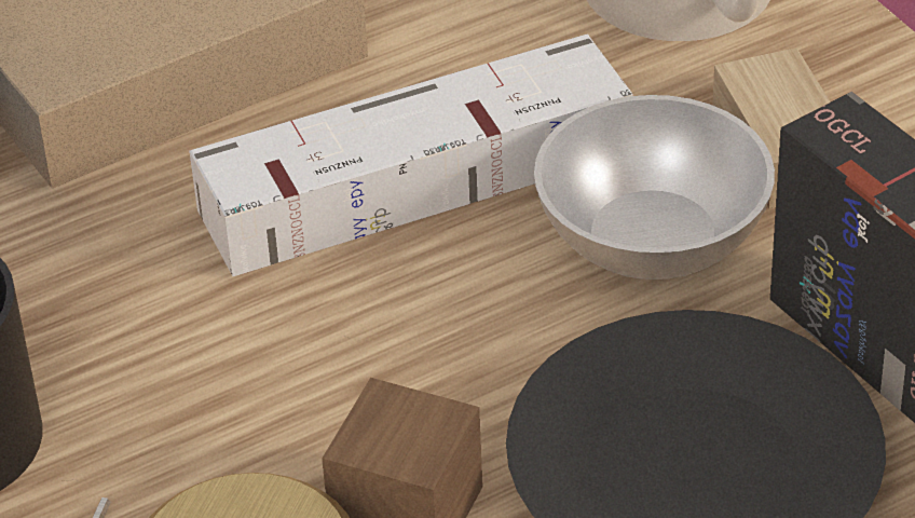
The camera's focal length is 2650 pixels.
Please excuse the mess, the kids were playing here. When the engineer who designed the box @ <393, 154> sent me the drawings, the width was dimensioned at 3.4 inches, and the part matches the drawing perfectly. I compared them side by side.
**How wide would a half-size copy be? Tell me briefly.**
It works out to 1.7 inches.

